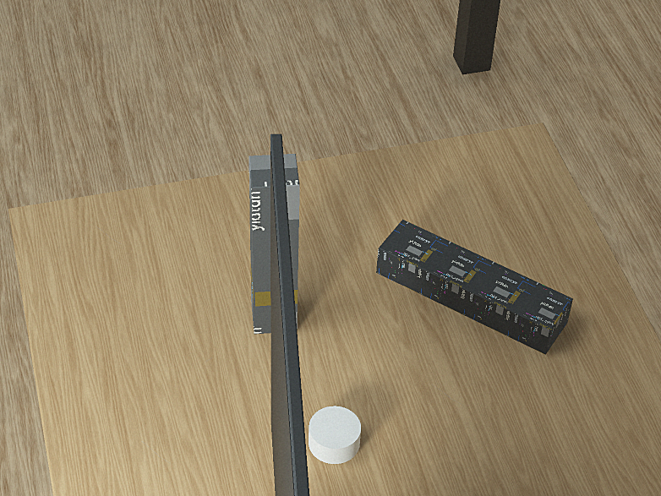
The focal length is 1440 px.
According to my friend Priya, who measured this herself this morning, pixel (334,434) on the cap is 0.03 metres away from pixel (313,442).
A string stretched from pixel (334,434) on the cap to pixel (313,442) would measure 0.03 metres.
